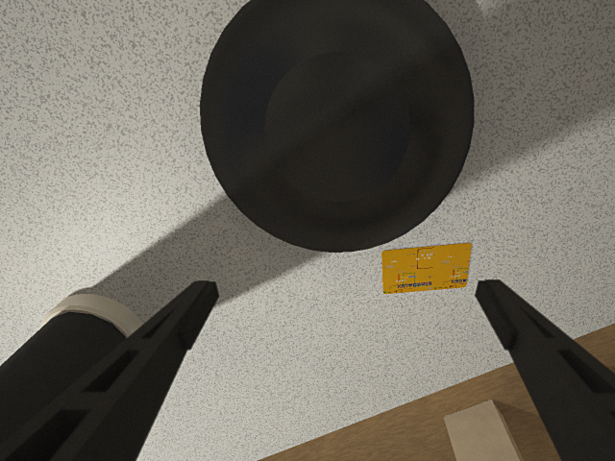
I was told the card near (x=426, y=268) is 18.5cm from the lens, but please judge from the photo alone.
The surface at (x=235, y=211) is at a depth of 28.9cm.
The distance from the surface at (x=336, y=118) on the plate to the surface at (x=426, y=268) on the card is 16.8cm.
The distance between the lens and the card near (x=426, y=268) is 30.1cm.
